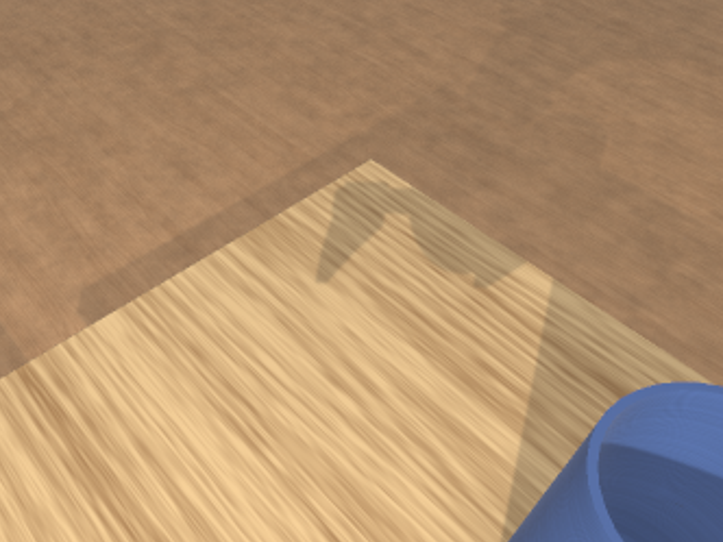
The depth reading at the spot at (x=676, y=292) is 125.3 cm.
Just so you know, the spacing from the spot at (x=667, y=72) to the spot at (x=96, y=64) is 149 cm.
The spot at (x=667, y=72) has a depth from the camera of 181 cm.
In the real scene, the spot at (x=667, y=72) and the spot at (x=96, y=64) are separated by 149 cm, point to point.
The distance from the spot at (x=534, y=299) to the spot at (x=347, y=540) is 18.5 cm.
